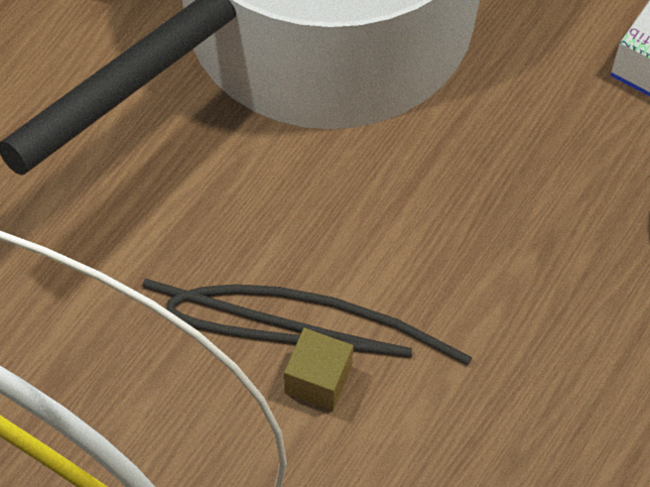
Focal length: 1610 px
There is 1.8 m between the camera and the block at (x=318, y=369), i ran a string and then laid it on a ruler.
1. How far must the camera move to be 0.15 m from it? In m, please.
1.65 m
